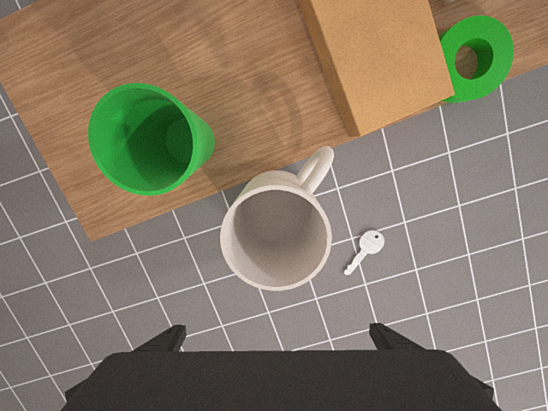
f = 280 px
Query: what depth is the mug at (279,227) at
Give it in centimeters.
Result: Looks like 28.5 cm.
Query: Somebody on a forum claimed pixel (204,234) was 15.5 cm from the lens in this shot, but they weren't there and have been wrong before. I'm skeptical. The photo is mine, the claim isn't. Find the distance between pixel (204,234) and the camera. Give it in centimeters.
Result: Depth: 29.3 cm.
